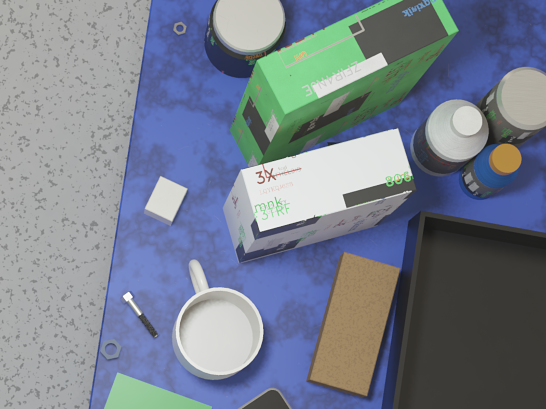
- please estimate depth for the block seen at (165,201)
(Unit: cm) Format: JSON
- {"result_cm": 161}
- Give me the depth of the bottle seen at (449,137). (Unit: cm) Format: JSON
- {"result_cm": 158}
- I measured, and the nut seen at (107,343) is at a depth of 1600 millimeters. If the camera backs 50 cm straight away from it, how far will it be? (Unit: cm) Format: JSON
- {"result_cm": 210}
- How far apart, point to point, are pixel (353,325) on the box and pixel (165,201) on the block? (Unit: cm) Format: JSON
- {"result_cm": 23}
